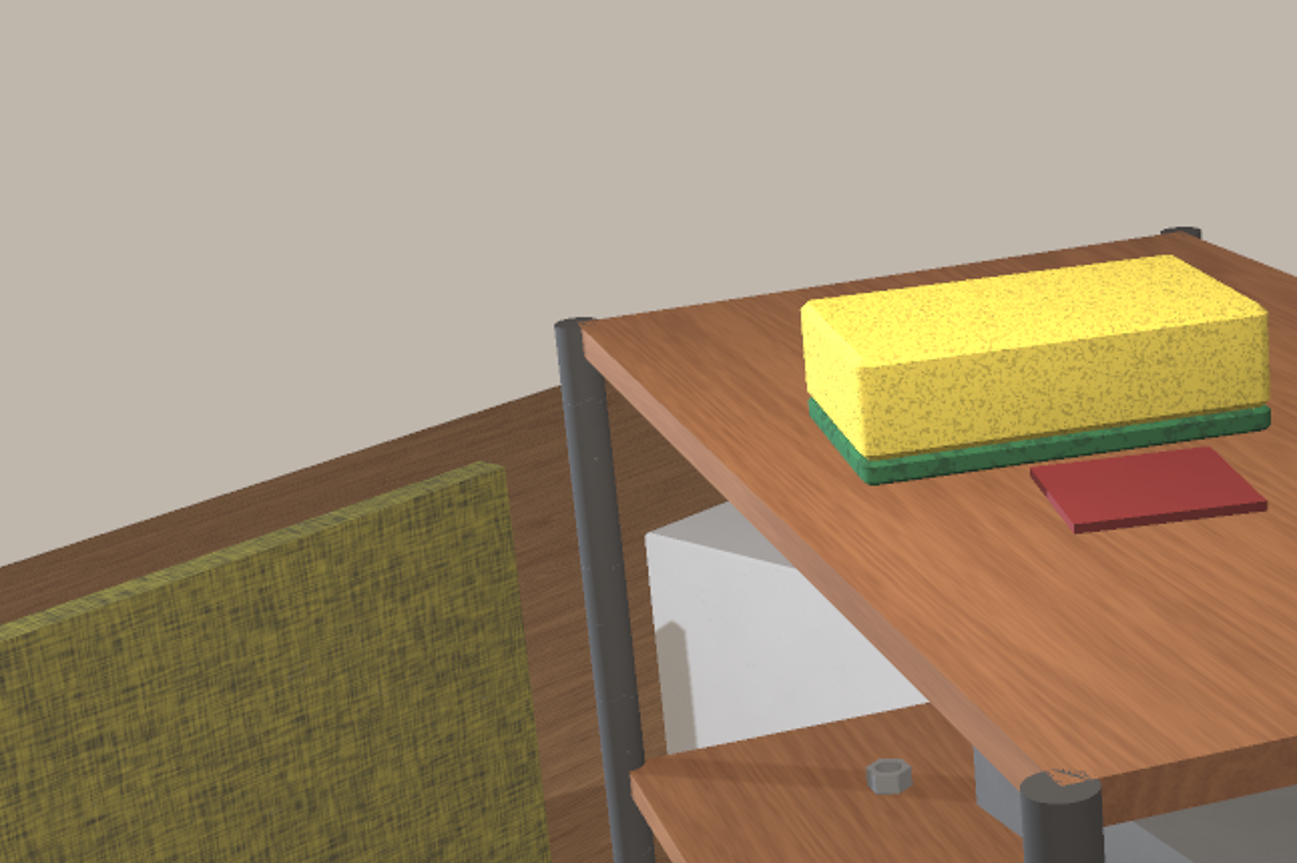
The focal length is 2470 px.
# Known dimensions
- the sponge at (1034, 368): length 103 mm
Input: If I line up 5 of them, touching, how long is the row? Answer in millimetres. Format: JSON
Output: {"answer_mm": 515}
